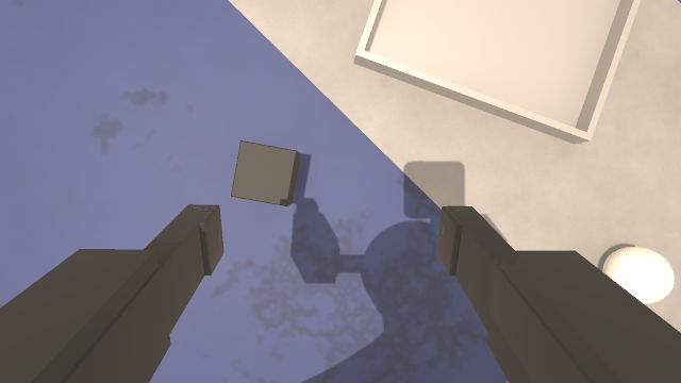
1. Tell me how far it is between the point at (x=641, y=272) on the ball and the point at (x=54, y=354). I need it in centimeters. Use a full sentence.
As the crow flies, the point at (x=641, y=272) on the ball to the point at (x=54, y=354) is 31.3 centimeters.
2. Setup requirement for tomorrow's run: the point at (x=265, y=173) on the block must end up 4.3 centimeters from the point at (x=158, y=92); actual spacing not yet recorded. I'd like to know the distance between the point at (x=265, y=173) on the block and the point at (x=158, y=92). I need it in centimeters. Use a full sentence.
The point at (x=265, y=173) on the block and the point at (x=158, y=92) are 11 centimeters apart.
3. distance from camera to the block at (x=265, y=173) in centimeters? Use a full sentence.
The distance from the camera to the block at (x=265, y=173) is 24.3 centimeters.
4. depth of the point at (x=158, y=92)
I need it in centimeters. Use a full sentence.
The camera depth at the point at (x=158, y=92) is 27.6 centimeters.
